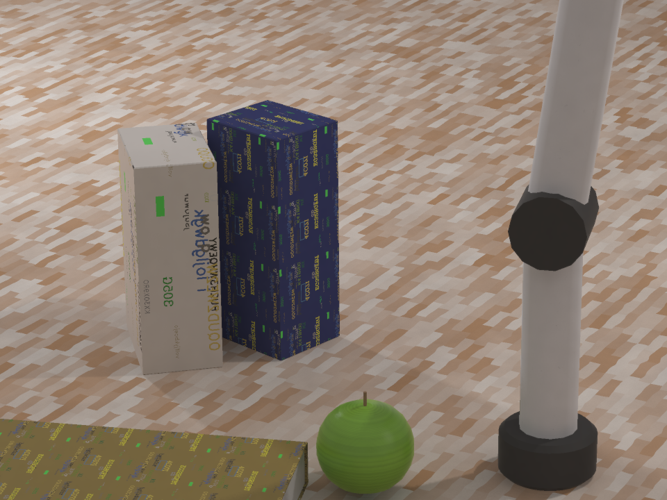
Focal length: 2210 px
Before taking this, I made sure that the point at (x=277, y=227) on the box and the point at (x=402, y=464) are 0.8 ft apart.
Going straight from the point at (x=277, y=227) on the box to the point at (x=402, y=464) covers 0.8 ft.
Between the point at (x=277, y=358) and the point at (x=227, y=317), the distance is 0.2 ft.
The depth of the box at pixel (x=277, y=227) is 5.1 ft.
